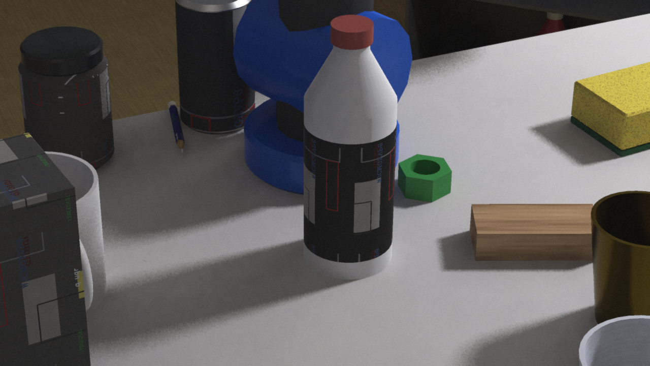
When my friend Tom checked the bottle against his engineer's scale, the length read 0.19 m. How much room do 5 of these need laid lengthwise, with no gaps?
That comes to 0.95 m.
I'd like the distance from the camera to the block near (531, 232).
It's 1.07 m away.
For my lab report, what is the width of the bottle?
0.06 m
